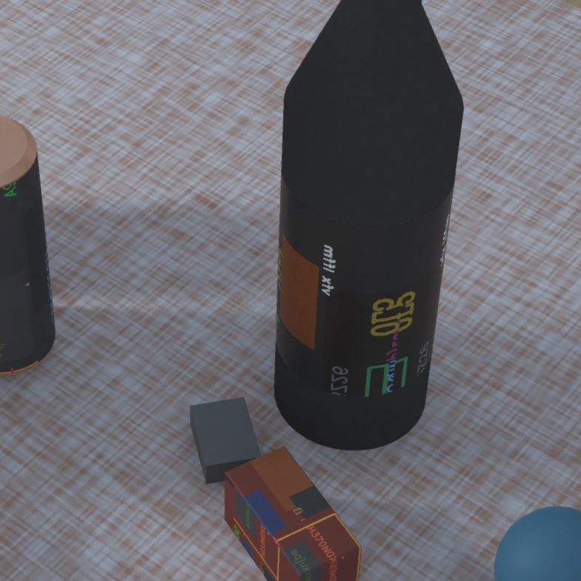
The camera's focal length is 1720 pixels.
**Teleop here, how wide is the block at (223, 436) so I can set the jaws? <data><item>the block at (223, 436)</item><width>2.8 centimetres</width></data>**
2.8 centimetres

